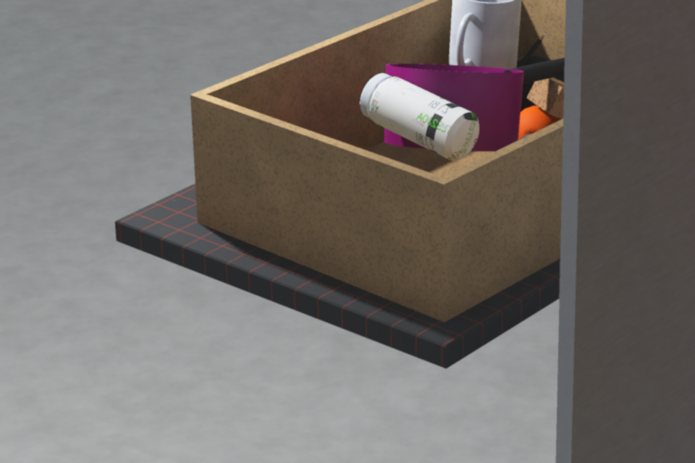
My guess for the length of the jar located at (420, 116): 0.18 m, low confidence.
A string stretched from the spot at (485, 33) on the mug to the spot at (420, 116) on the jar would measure 0.31 m.
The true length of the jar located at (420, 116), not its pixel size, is 0.15 m.
